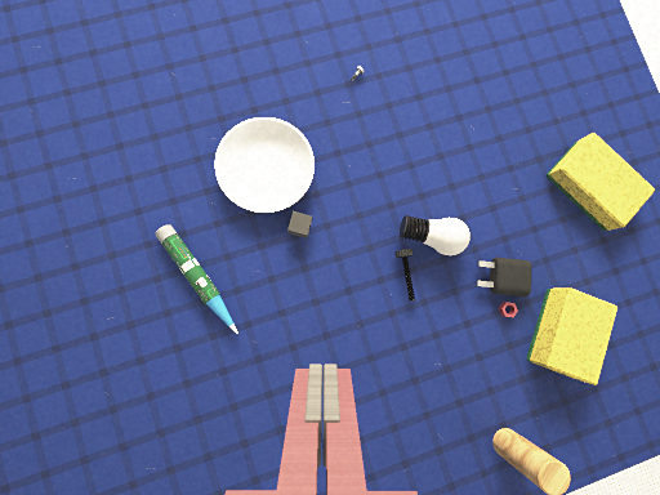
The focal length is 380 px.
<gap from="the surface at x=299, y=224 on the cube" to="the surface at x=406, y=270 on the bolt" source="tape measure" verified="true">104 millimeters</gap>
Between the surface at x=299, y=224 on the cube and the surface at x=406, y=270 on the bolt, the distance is 104 millimeters.
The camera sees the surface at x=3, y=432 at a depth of 310 millimeters.
